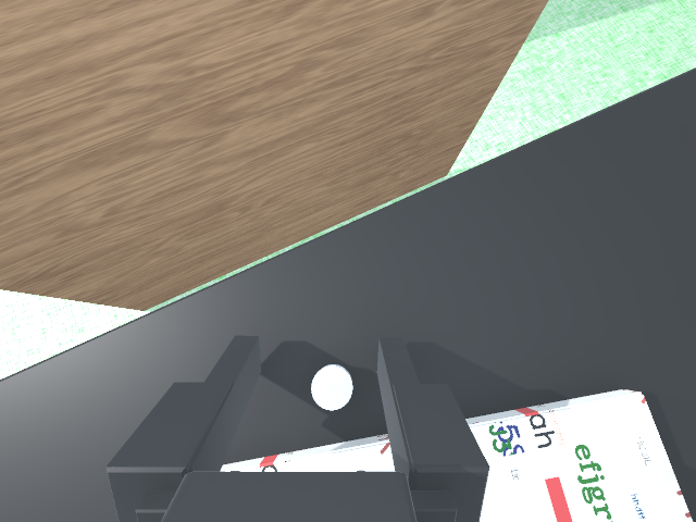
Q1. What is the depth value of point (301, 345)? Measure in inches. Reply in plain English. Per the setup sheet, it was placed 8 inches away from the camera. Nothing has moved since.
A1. The camera is 8 inches from point (301, 345).

